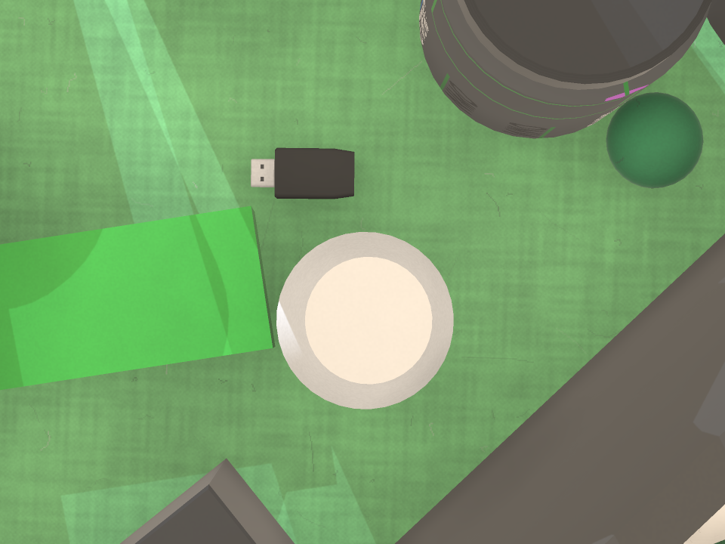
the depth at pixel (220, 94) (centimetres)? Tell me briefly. The camera depth at pixel (220, 94) is 54.9 centimetres.
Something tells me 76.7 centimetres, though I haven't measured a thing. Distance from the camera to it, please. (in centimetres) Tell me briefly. Measured from the camera, pixel (220, 94) is 54.9 centimetres away.
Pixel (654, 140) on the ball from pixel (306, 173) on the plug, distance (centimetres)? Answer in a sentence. In the real scene, pixel (654, 140) on the ball and pixel (306, 173) on the plug are separated by 10 centimetres, point to point.
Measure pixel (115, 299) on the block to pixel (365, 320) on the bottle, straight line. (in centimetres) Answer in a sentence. The direct distance between pixel (115, 299) on the block and pixel (365, 320) on the bottle works out to 10.7 centimetres.
